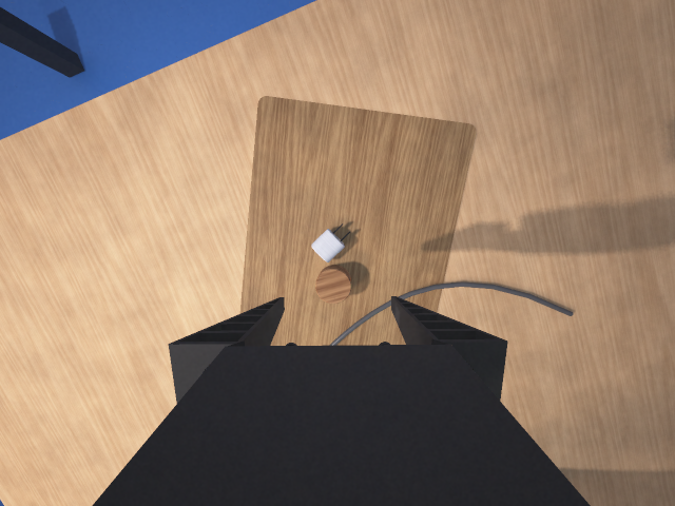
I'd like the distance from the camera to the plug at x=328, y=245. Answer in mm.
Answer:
That's 273 millimetres.
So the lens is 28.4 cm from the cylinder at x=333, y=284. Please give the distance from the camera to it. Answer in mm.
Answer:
I'll go with the given 284 millimetres.
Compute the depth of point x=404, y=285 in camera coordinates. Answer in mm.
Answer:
It's 308 millimetres away.
